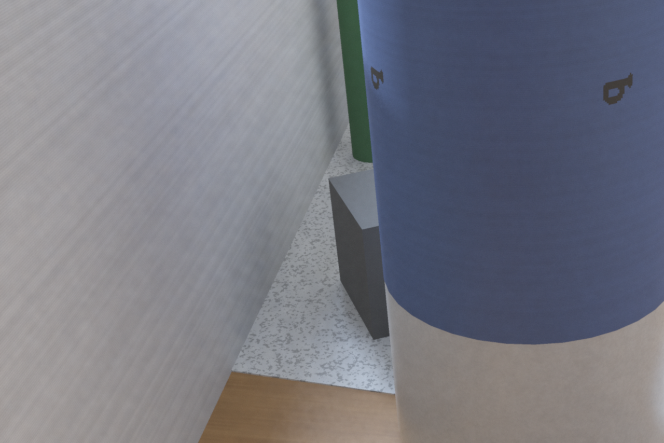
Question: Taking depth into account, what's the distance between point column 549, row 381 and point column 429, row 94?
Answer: Approximately 6 cm.

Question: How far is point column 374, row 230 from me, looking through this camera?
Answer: Approximately 24.9 cm.

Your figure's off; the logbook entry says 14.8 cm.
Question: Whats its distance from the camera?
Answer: 14.8 cm.

